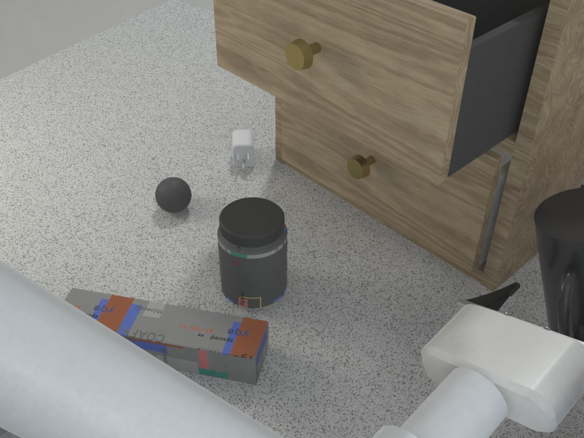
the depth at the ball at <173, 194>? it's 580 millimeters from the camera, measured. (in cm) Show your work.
Depth = 58.0 cm, as given
Answer: 58.0 cm
